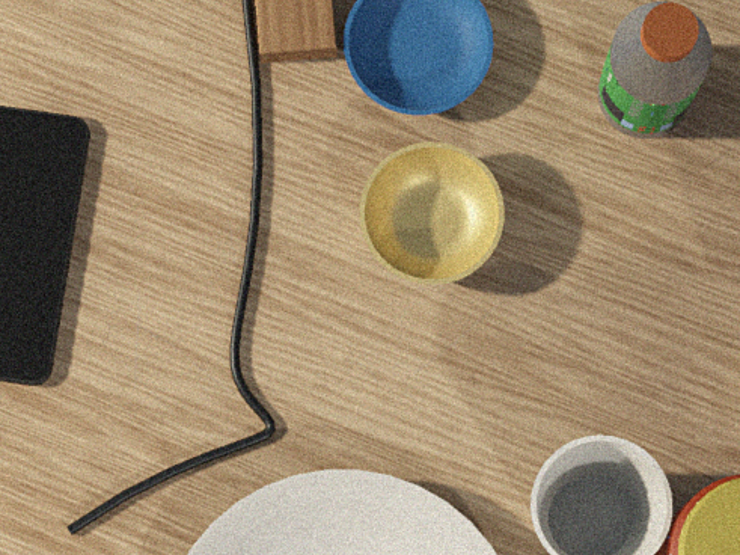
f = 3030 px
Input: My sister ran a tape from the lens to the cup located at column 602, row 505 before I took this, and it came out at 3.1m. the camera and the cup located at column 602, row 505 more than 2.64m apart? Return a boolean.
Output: True
